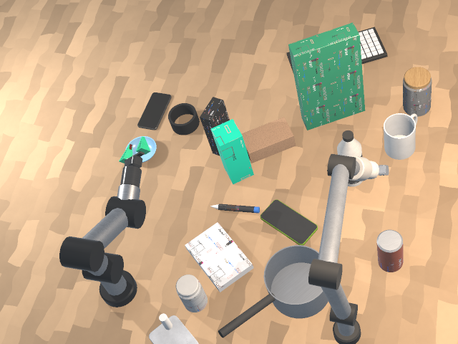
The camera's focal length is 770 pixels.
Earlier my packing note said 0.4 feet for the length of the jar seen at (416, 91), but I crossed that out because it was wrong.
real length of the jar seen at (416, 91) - 0.5 feet
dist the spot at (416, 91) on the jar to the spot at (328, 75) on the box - 0.9 feet
